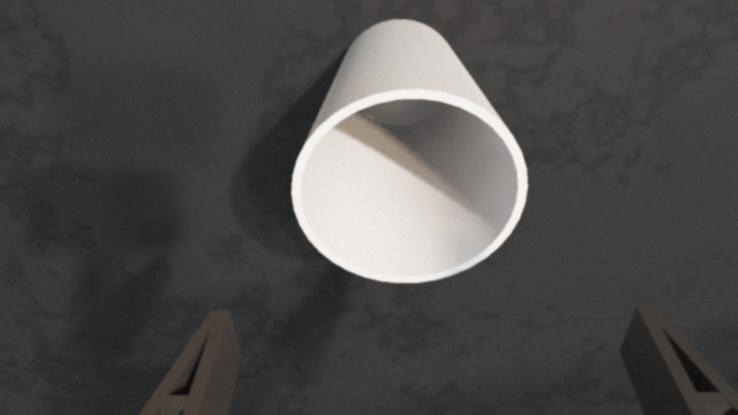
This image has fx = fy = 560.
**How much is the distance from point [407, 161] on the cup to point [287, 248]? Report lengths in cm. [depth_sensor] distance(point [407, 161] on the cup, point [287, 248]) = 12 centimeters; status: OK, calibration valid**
12 centimeters

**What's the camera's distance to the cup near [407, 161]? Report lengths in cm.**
Roughly 28.2 centimeters

